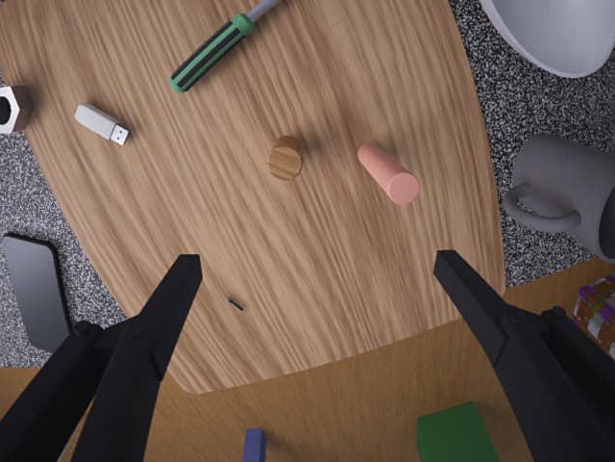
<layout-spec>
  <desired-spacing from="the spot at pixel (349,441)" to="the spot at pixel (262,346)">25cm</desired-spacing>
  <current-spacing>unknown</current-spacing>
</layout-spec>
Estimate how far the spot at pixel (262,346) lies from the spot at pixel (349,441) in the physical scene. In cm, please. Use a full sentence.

The vector from the spot at pixel (349,441) to the spot at pixel (262,346) has a length of 146.7cm.

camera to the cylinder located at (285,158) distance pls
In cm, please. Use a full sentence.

In camera coordinates, the cylinder located at (285,158) has a depth of 19.7cm.

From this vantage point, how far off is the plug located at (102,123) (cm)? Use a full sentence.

Seen from the camera, the plug located at (102,123) lies at a depth of 21.6cm.

